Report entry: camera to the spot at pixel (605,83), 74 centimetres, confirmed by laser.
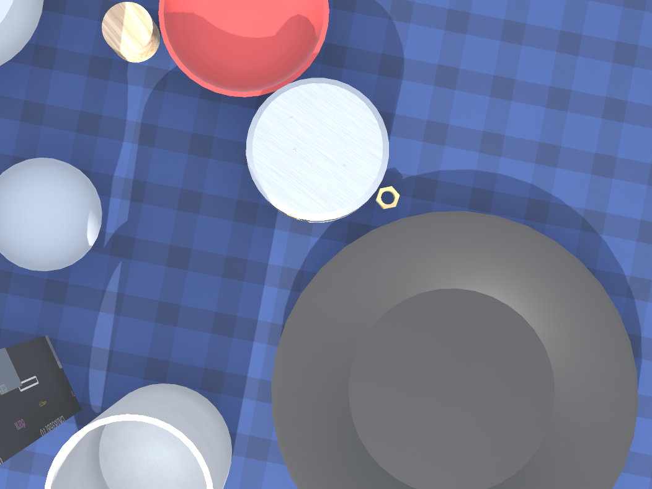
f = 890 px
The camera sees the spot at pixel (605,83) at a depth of 74 centimetres.
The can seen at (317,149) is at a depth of 68.7 centimetres.
